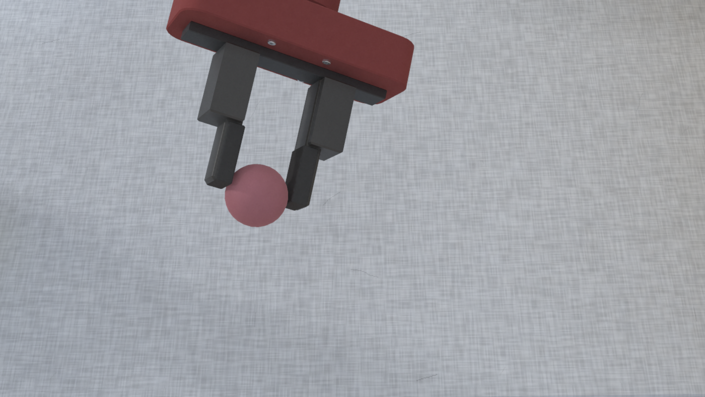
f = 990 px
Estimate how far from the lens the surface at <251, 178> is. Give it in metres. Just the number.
0.543
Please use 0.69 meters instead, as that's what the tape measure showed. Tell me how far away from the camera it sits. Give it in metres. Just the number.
0.69
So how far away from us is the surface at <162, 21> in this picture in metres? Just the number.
1.117
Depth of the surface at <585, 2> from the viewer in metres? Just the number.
1.113
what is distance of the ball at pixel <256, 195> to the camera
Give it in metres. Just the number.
0.686
